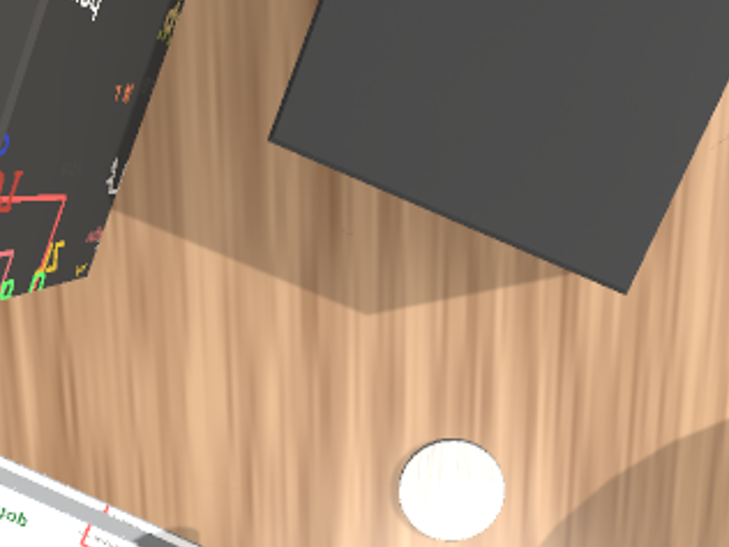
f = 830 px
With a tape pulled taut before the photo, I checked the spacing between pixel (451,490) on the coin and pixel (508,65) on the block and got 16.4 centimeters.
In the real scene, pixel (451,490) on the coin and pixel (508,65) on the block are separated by 16.4 centimeters, point to point.
